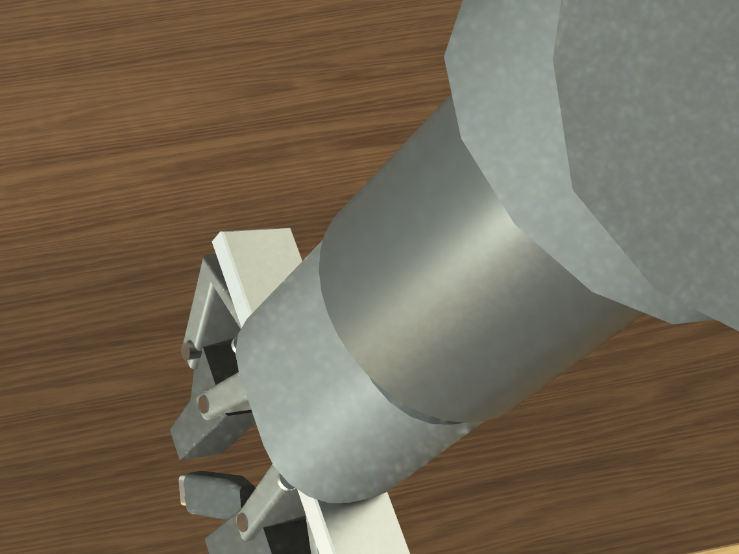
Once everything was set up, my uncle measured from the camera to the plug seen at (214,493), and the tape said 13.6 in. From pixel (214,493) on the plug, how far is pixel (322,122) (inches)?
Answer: 60.4 in
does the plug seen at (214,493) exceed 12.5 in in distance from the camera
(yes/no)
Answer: Yes
